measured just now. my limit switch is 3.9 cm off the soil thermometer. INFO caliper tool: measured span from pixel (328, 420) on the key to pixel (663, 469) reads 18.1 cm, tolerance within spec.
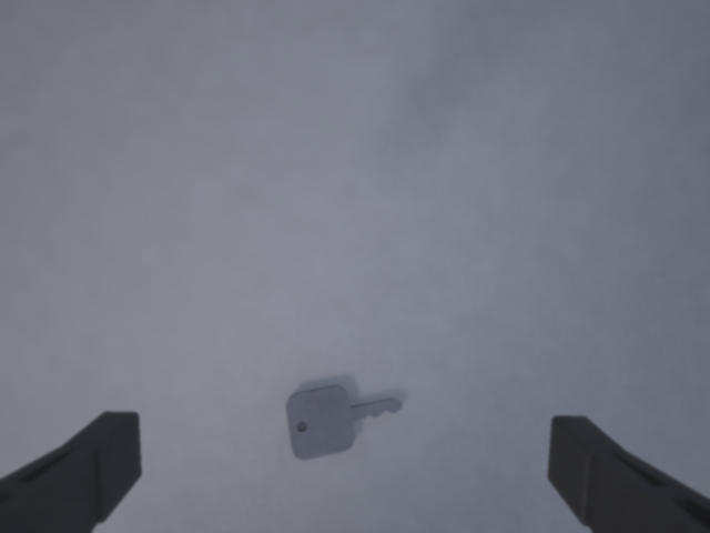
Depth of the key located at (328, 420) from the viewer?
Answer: approx. 18.9 cm
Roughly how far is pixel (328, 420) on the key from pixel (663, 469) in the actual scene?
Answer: 18.1 cm
